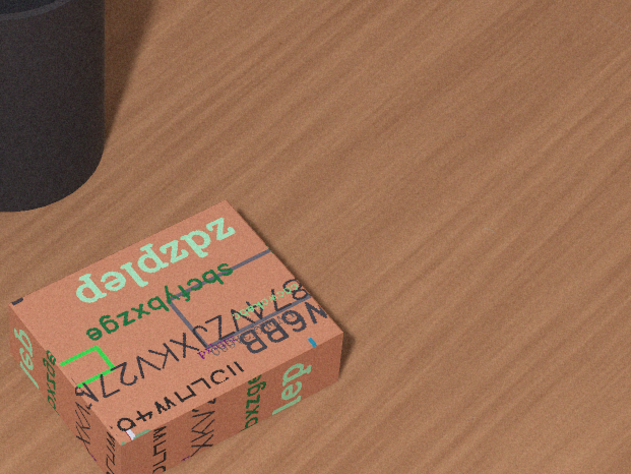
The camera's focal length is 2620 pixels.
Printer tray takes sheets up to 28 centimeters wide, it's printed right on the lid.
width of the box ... 9 centimeters
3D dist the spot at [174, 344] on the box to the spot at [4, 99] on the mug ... 10 centimeters
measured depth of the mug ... 89 centimeters
